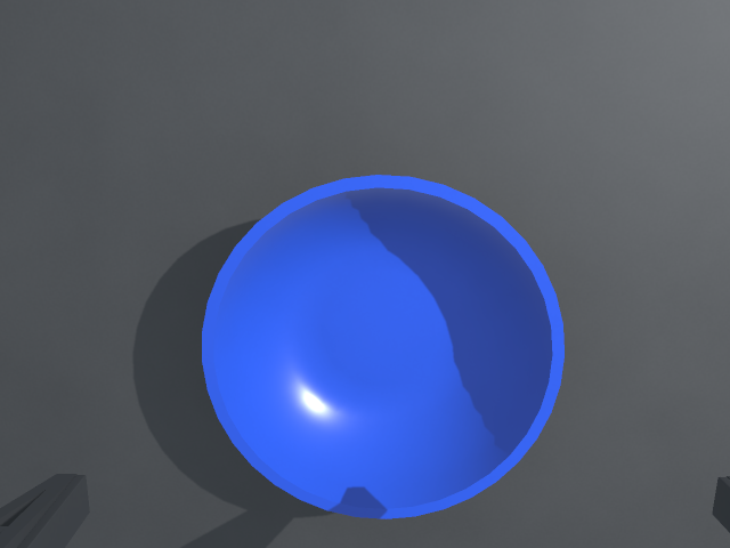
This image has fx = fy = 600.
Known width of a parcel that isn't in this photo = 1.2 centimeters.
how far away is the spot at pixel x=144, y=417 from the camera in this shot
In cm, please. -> 18.5 centimeters.
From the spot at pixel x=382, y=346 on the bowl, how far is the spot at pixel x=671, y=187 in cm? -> 9.1 centimeters.
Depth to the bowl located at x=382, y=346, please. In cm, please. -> 17.4 centimeters.
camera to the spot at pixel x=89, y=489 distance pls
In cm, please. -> 19.1 centimeters.
